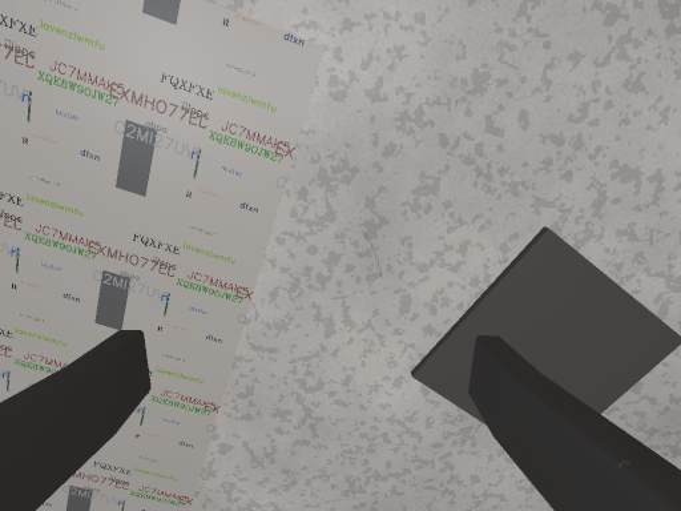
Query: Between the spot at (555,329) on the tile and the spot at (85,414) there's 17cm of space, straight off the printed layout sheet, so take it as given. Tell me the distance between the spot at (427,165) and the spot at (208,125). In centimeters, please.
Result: It comes to 8.5cm.
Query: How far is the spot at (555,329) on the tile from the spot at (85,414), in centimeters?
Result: Straight line: 17cm.
